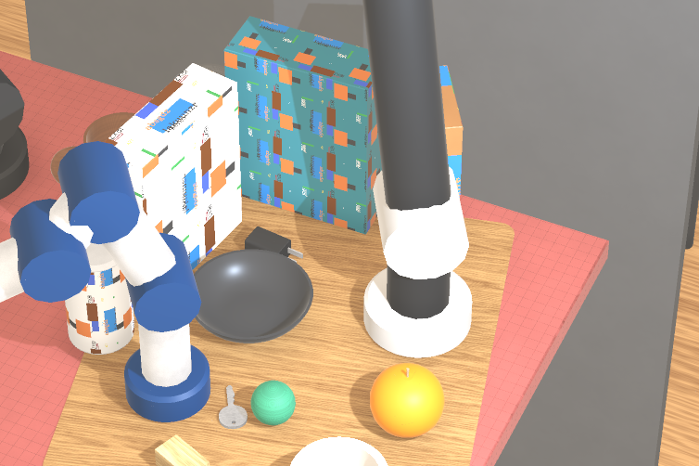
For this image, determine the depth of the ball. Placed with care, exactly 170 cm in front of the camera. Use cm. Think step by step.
Distance ≈ 170.0 cm, as given
No estimate is needed, so the answer is 170.0 cm.
